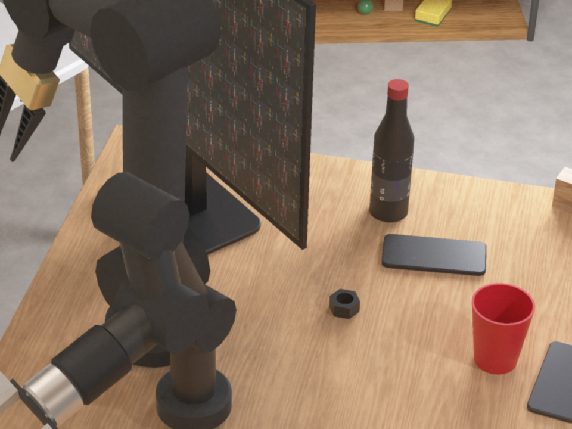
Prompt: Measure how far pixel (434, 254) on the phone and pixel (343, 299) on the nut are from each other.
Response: Approx. 0.17 m.

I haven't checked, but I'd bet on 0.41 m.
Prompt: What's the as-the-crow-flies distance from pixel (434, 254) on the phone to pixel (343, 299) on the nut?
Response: Approx. 0.17 m.

